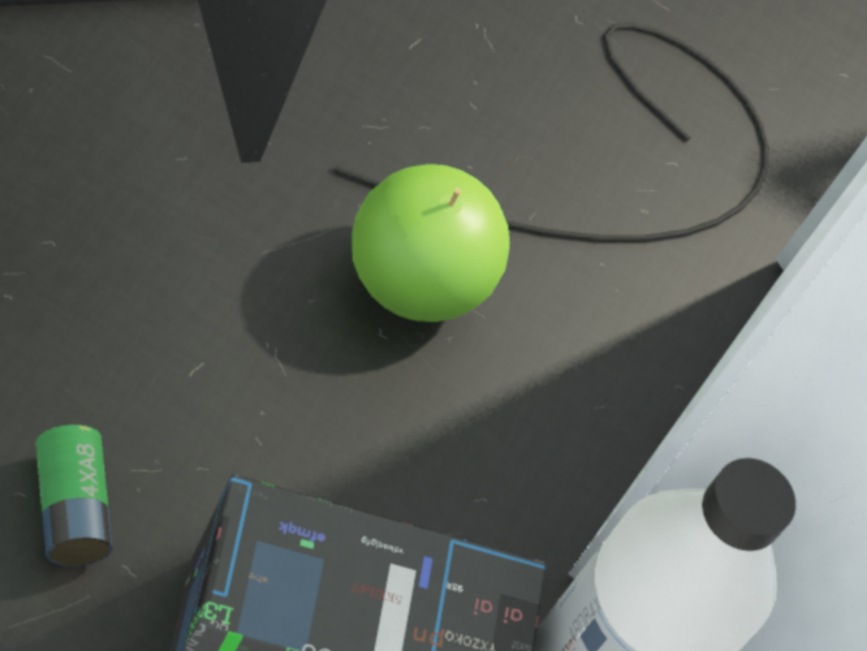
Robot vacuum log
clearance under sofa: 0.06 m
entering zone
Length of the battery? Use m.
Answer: about 0.055 m
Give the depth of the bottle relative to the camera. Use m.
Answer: about 0.957 m
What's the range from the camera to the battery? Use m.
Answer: about 1.044 m
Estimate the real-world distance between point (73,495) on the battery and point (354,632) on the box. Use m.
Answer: about 0.132 m
